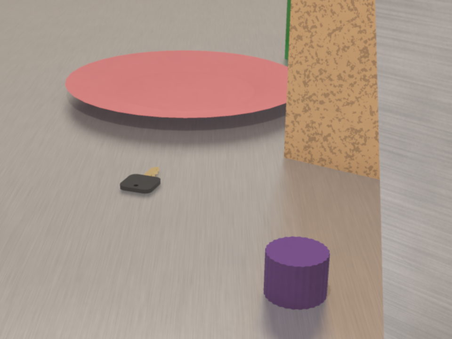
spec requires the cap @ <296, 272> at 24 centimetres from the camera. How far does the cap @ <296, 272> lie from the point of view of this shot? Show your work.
Actual size ≈ 3.9 cm
Endpoints: (264, 271), (328, 274)
Apparent size = sqrt((328 - 264)^2 + (274 - 271)^2) = 64 px
Focal length ≈ 820 px
Depth = focal length * actual size / apparent size = 820 * 3.9 / 64 = 50.0 cm
